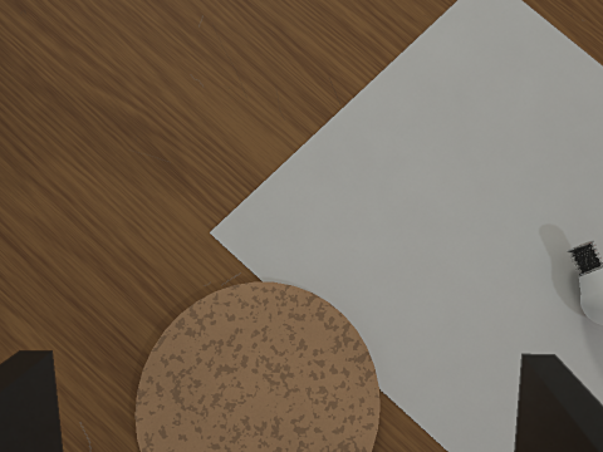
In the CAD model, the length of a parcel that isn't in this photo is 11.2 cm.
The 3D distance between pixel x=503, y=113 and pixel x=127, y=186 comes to 20 cm.
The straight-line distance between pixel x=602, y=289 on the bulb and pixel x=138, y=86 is 24.2 cm.
